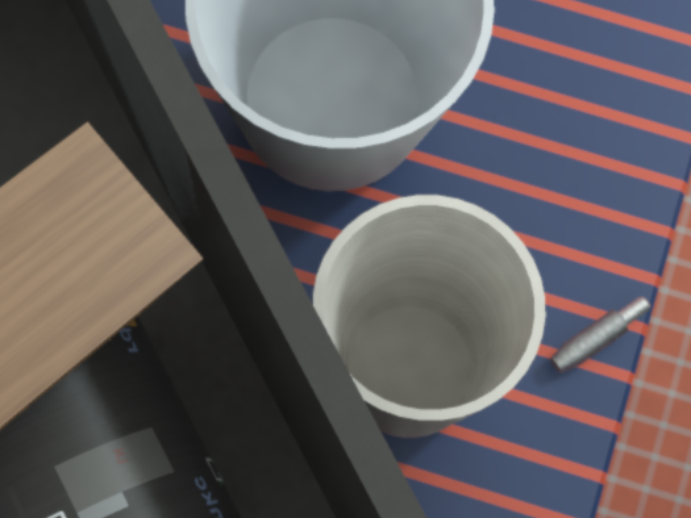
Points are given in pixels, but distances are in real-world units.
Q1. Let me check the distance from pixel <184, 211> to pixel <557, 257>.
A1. 12.7 cm.

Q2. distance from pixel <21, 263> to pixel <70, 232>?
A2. 1.5 cm.

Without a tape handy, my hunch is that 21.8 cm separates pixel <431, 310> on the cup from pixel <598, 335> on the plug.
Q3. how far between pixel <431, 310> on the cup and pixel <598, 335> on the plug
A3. 5.5 cm.

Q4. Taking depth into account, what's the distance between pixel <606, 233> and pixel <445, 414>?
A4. 13 cm.

